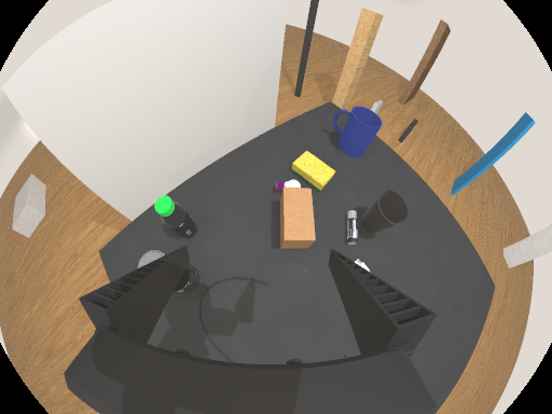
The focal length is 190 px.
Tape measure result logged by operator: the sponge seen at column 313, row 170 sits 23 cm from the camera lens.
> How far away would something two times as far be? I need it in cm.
46 cm
